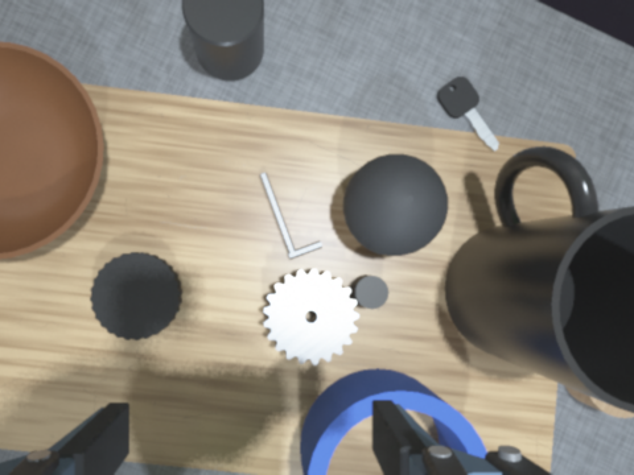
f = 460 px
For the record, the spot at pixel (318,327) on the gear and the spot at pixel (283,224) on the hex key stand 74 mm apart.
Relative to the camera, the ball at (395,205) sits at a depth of 264 mm.
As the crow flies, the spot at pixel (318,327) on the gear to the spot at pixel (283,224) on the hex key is 74 mm.
